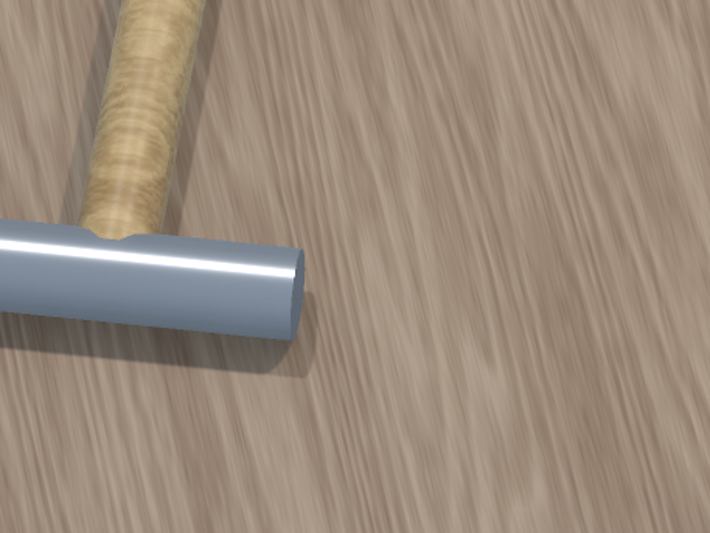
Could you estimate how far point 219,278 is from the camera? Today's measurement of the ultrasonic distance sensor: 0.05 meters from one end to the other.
1.66 meters
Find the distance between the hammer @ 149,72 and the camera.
1.69 meters
